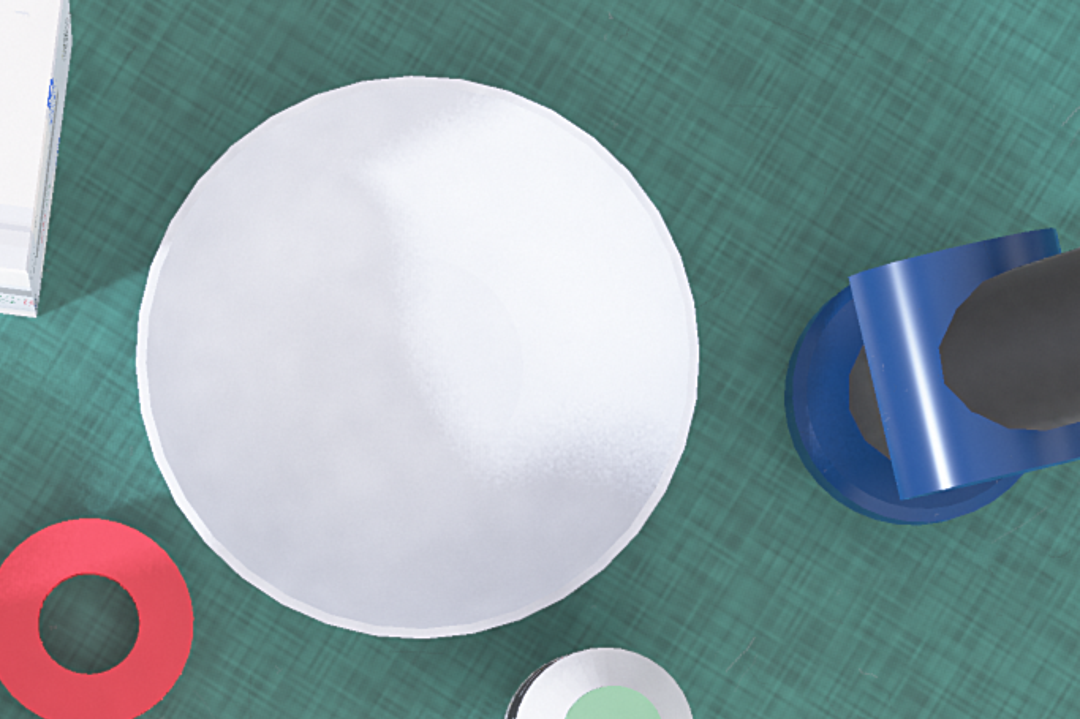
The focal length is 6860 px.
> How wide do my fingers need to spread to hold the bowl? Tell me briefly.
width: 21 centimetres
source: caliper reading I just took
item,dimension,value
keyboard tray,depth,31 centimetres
Based on your figure, 21 centimetres.
